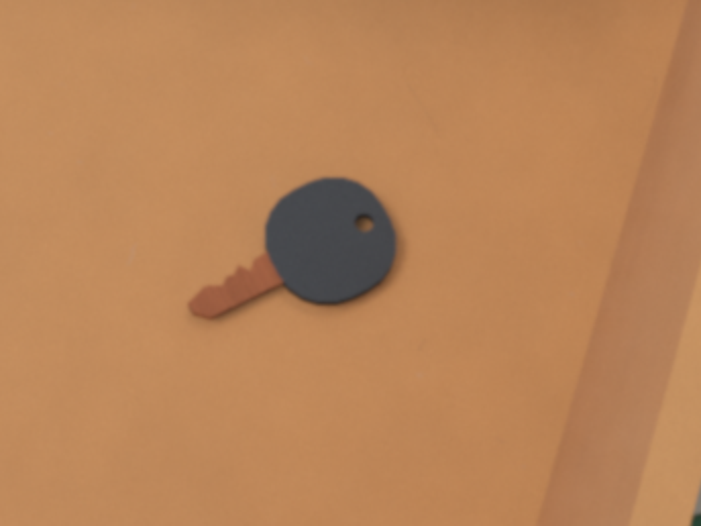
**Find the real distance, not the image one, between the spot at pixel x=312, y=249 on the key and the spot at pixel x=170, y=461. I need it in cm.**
5.4cm

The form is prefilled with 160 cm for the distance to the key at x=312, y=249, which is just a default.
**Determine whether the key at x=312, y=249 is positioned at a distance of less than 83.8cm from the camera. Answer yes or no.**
Yes

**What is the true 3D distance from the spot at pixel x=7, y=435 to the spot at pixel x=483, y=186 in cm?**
11.5cm

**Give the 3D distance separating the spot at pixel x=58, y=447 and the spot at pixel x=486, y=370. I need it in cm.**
9.1cm

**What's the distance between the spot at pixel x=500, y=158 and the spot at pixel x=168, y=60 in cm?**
7.6cm

